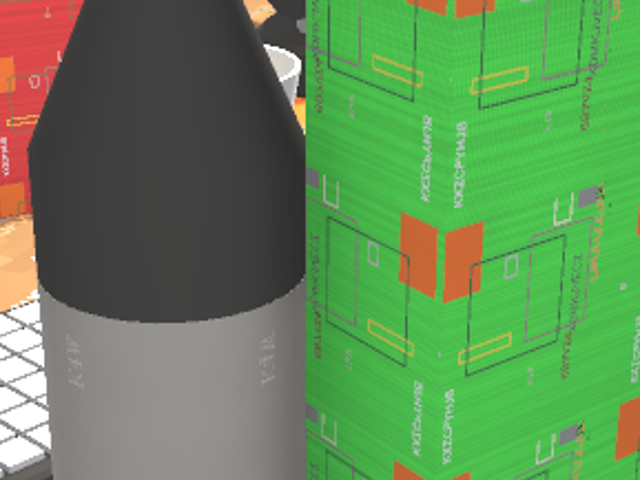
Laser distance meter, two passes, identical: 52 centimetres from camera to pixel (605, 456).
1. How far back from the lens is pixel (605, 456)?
No need to estimate: it's 52 centimetres.
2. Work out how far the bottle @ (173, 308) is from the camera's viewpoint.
The camera is 46.4 centimetres from the bottle @ (173, 308).
